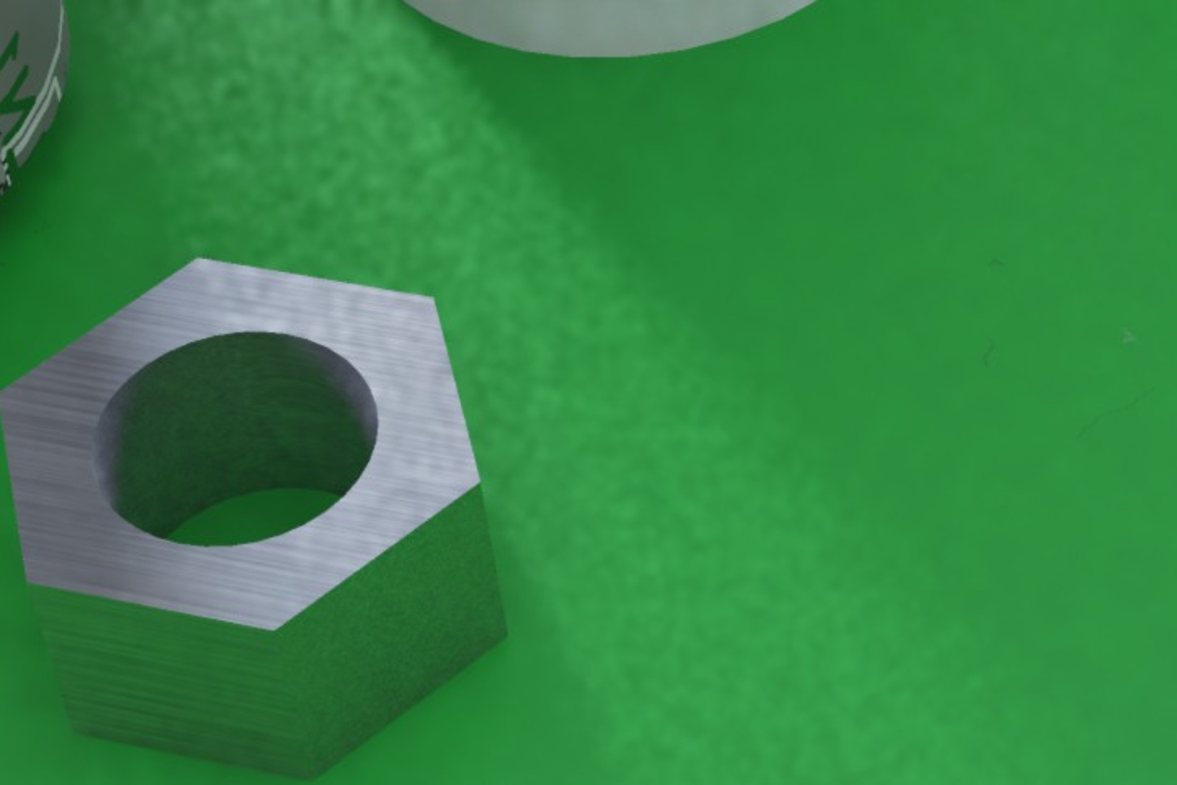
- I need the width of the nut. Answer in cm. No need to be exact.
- Approx. 4 cm.
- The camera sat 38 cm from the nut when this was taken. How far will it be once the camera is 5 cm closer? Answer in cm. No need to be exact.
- 33 cm.
